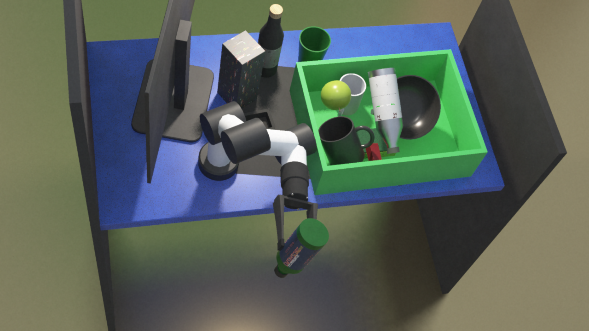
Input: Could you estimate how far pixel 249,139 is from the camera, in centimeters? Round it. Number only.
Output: 168
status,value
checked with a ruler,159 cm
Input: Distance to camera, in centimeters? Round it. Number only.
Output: 159
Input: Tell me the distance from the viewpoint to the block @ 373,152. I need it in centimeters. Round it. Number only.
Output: 186
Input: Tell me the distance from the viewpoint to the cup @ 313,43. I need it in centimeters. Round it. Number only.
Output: 200
